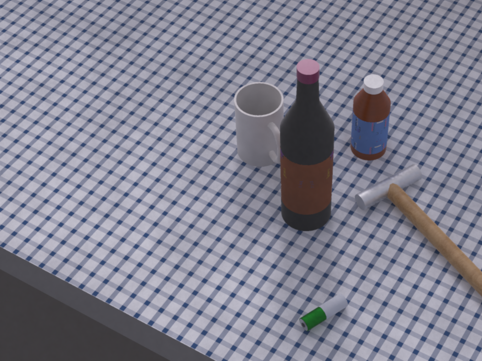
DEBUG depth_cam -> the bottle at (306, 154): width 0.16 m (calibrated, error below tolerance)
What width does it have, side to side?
0.16 m
